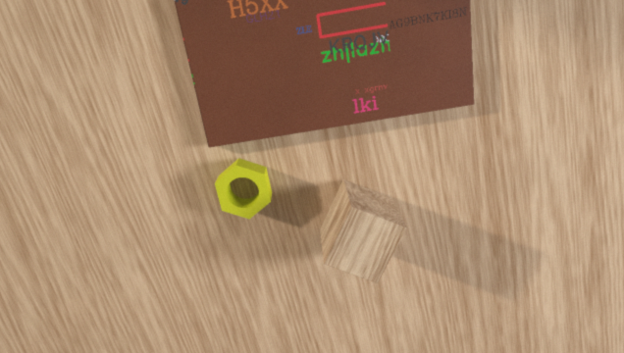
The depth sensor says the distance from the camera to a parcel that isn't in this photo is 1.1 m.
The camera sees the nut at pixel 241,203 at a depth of 0.317 m.
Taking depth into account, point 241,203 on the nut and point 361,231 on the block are 0.084 m apart.
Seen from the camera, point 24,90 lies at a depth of 0.3 m.
